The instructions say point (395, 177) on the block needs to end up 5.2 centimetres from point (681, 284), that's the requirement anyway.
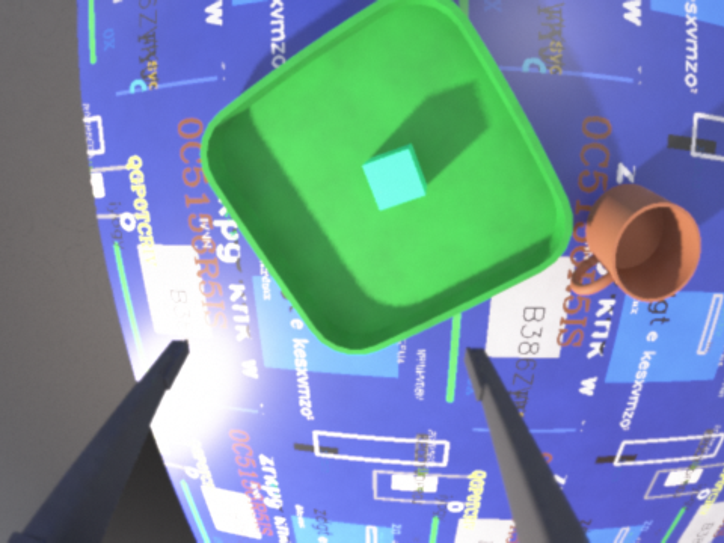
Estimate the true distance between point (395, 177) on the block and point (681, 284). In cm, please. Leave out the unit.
27.2
